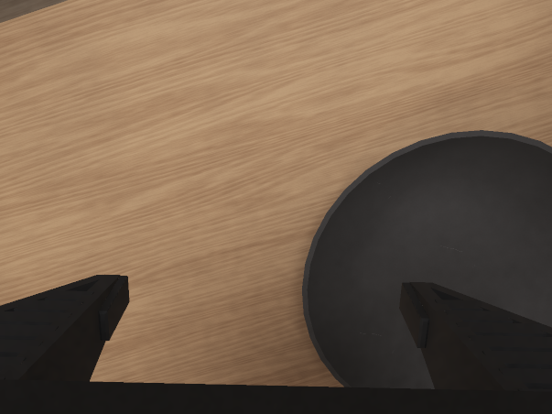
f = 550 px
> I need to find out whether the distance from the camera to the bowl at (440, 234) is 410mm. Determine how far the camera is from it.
333mm.
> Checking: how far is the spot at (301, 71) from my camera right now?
308mm.
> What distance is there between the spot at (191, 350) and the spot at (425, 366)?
150mm.
